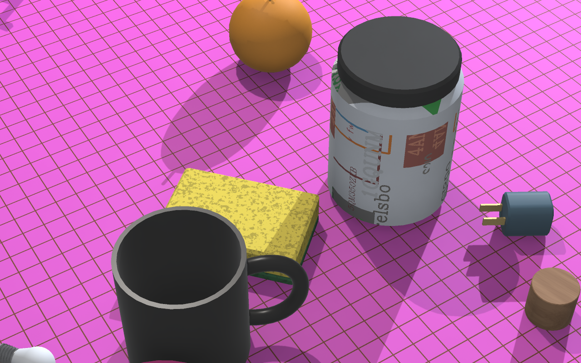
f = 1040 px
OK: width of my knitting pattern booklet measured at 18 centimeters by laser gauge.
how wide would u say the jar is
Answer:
roughly 8.3 centimeters
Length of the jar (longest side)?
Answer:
It's 14.1 centimeters long.
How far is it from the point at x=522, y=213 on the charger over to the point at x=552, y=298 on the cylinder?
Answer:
7.3 centimeters
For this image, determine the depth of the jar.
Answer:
64.3 centimeters, roughly.
